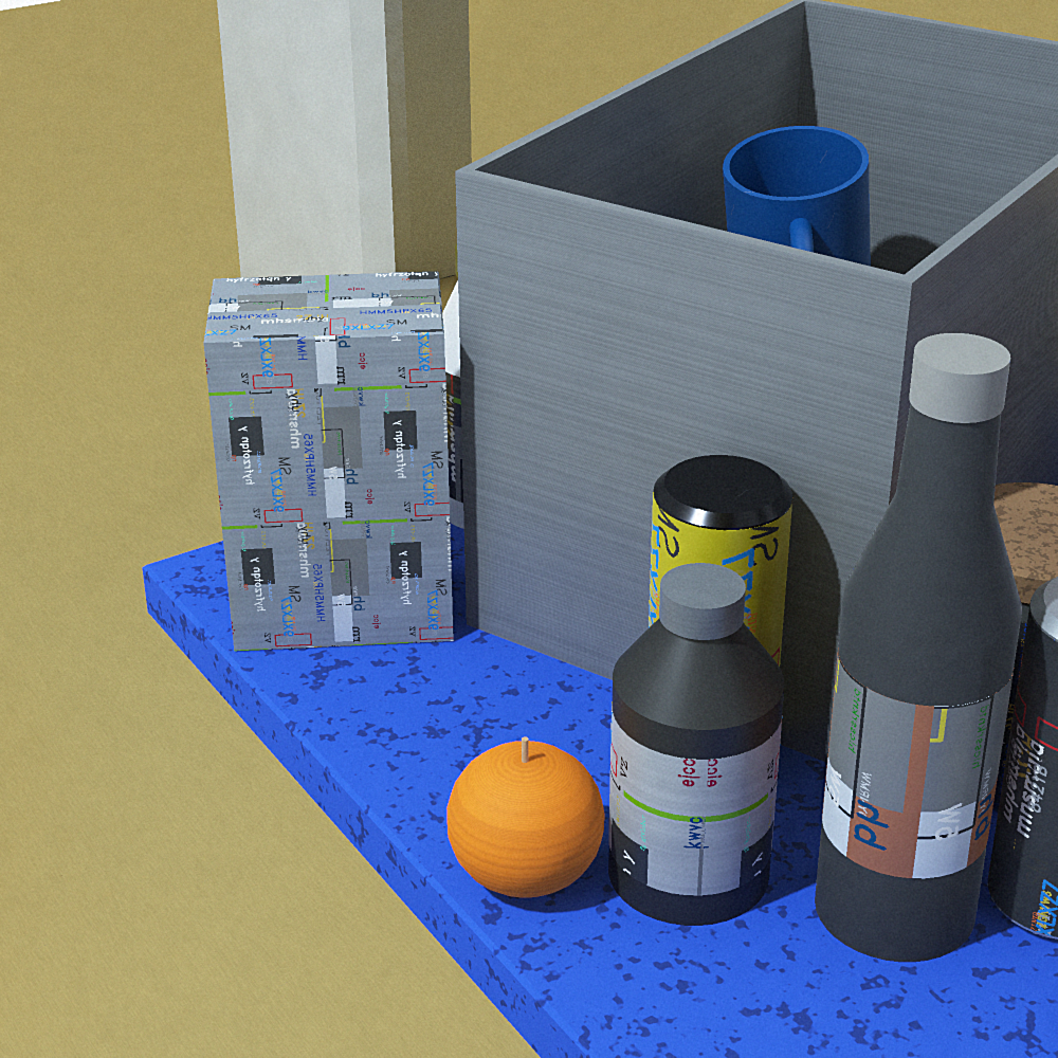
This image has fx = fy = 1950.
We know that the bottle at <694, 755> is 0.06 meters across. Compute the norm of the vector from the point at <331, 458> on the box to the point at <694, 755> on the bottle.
0.23 meters
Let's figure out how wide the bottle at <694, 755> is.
According to the information above, 0.06 meters.
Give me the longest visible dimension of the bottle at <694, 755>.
0.14 meters.
